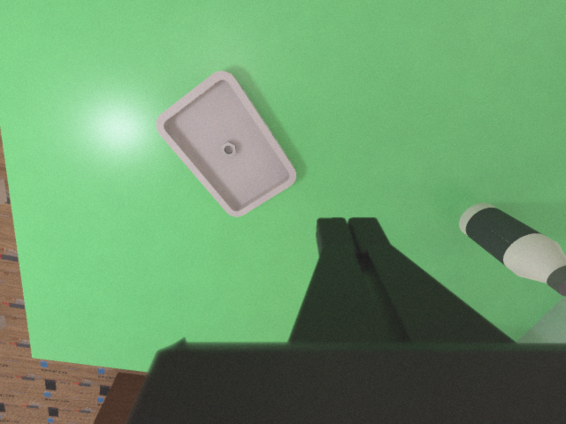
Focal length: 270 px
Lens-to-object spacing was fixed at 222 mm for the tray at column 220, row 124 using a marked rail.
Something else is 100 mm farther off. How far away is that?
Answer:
322 mm
